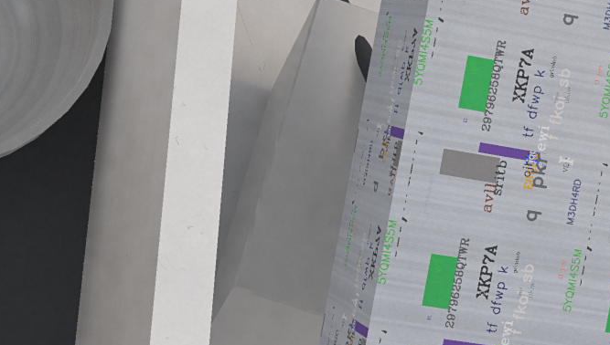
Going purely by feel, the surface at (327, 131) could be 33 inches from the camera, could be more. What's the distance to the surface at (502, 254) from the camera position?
About 19.9 inches.
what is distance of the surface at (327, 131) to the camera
That's 24.4 inches.
